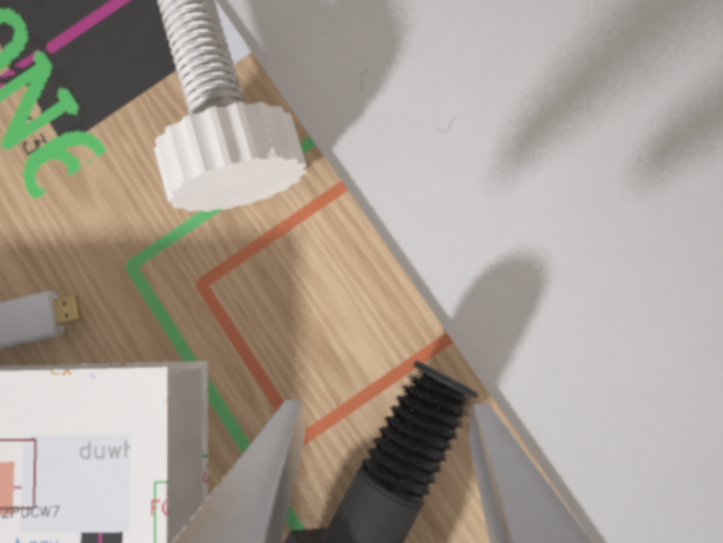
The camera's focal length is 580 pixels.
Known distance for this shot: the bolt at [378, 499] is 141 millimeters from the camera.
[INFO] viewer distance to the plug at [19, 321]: 171 millimeters
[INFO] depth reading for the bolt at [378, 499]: 141 millimeters
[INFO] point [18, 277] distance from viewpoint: 178 millimeters
